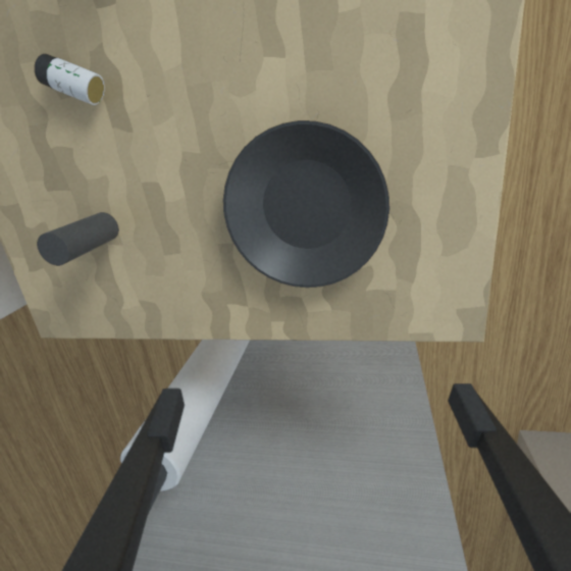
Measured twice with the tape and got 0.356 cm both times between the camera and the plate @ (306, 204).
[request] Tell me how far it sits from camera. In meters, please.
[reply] 0.356 cm can't be right. It looks like about 0.356 m.
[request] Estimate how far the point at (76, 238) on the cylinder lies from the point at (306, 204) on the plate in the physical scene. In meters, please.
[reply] 0.214 m
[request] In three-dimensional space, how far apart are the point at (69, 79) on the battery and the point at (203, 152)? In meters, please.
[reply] 0.125 m
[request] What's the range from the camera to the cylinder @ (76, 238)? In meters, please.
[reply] 0.349 m
